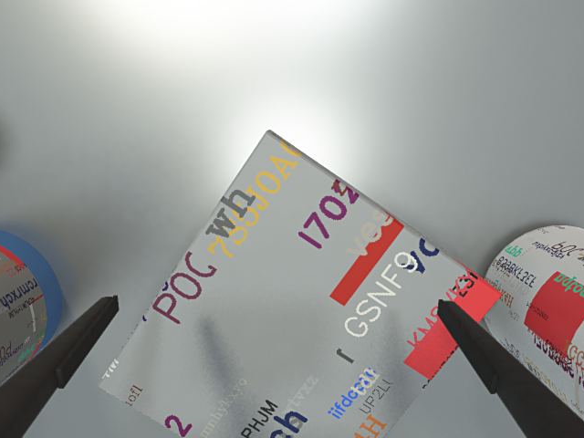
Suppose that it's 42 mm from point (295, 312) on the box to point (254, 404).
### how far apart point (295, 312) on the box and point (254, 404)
42 mm.

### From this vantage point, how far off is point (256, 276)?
About 175 mm.

